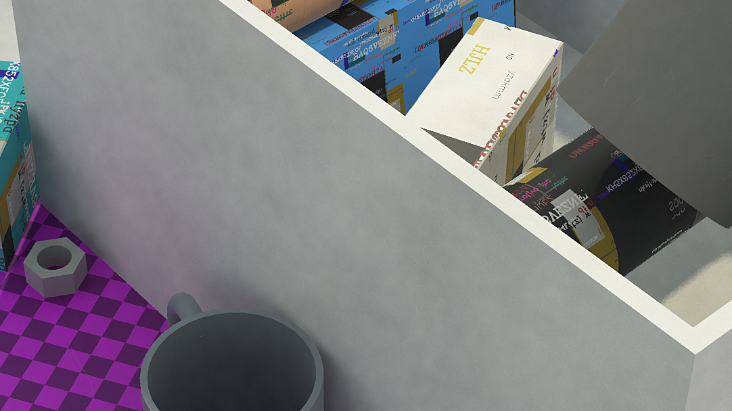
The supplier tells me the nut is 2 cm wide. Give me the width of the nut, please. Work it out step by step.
Real span = 2.0 cm (given)
No estimate is needed, so the answer is 2.0 cm.
